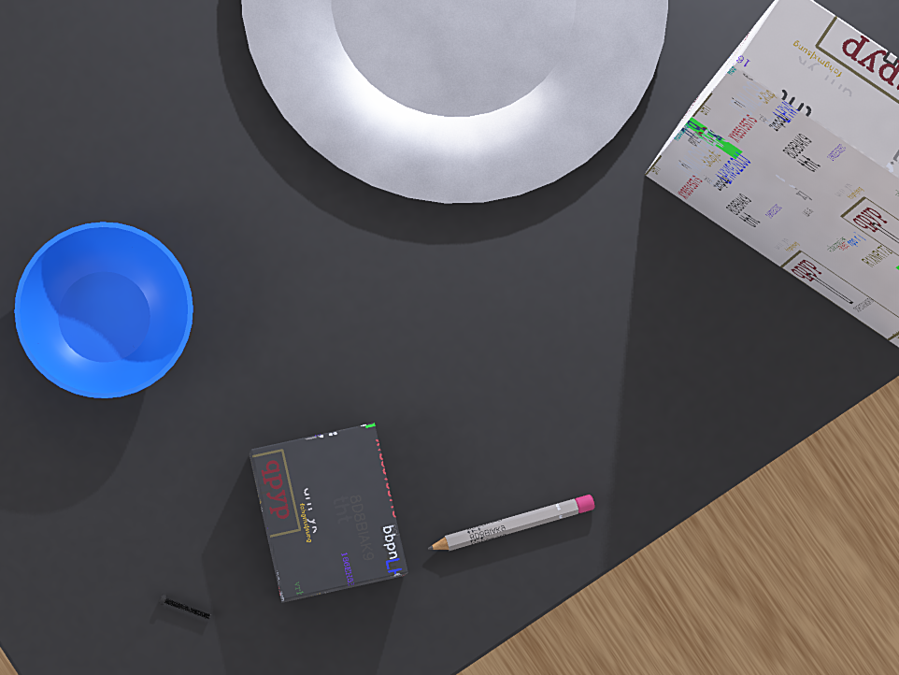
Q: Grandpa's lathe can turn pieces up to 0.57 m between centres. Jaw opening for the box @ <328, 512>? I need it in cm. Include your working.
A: Distance from the camera ≈ 200.9 cm
Opposite edges: (265, 526), (390, 498)
Apparent size = sqrt((390 - 265)^2 + (526 - 498)^2) = 128 px
Focal length ≈ 3400 px
Actual size = distance from the camera * apparent size / focal length = 200.9 * 128 / 3400 = 7.6 cm
